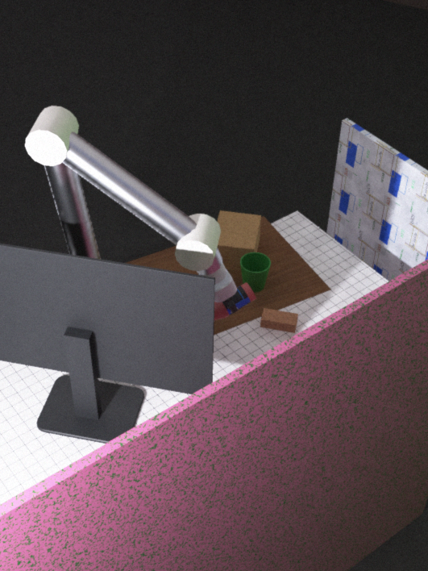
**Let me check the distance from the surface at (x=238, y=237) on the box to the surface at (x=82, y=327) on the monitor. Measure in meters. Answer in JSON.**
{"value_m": 0.67}

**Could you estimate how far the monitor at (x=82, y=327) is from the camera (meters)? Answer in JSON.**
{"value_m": 1.85}

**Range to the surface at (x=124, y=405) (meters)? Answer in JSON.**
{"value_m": 2.05}

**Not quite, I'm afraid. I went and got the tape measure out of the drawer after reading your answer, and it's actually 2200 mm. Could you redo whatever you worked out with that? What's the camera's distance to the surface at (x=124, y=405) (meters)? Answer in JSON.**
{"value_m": 2.2}

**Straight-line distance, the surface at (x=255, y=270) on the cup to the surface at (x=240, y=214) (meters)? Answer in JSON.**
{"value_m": 0.19}

